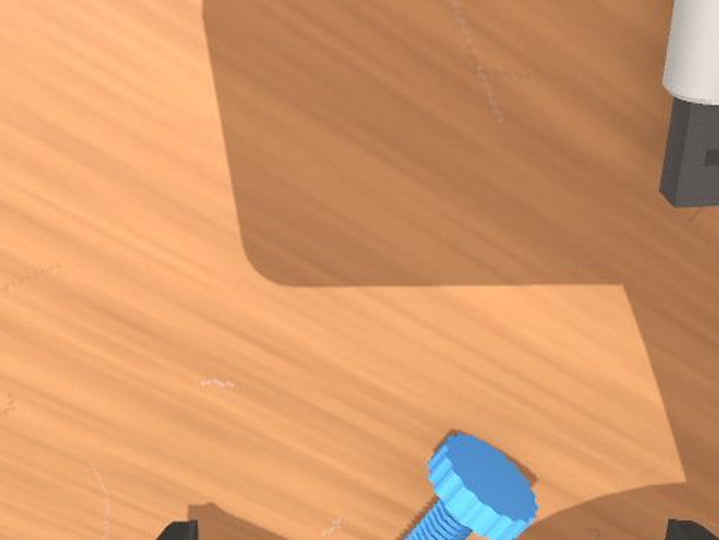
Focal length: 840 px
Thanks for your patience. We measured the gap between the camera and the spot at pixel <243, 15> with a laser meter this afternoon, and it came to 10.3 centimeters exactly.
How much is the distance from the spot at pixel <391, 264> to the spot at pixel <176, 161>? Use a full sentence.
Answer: The segment joining the spot at pixel <391, 264> and the spot at pixel <176, 161> has a length of 3.4 centimeters.
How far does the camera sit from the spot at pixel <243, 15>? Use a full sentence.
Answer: The range from the camera to the spot at pixel <243, 15> is 10.3 centimeters.
